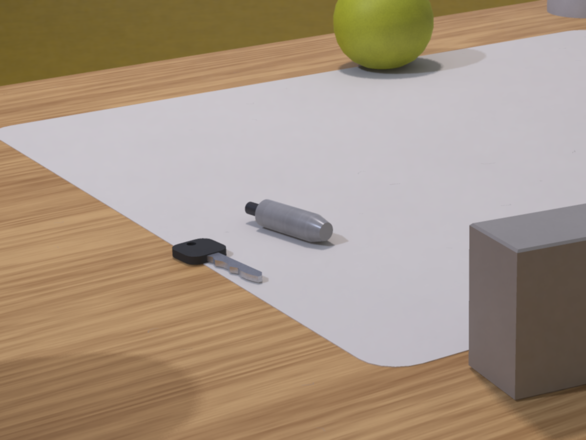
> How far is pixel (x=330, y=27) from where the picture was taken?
164 in
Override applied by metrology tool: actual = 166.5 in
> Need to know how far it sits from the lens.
166.5 in
